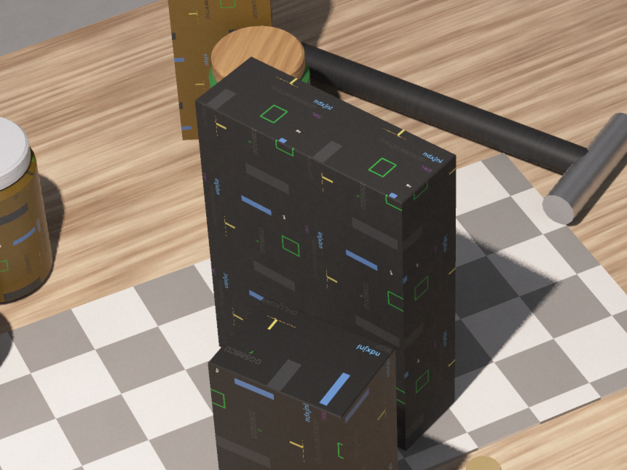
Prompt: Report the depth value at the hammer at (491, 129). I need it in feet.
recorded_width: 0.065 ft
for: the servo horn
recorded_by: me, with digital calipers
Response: 6

